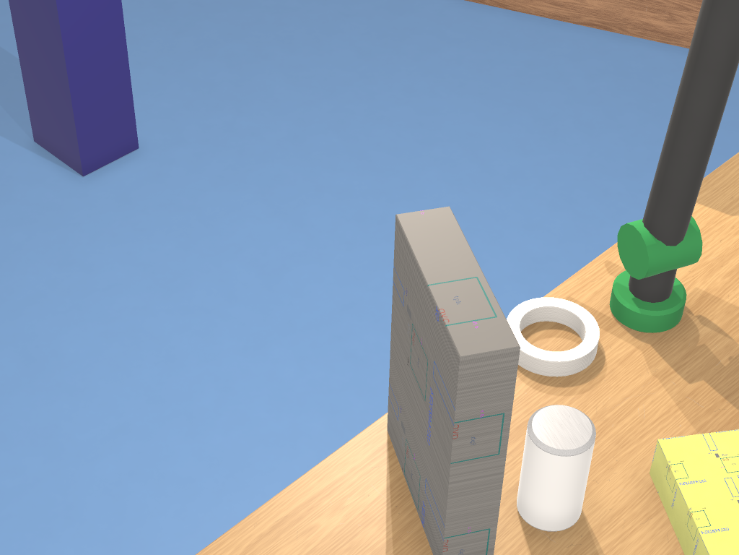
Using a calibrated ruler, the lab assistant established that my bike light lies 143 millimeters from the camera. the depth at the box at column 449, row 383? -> Roughly 1139 millimeters from the viewpoint.
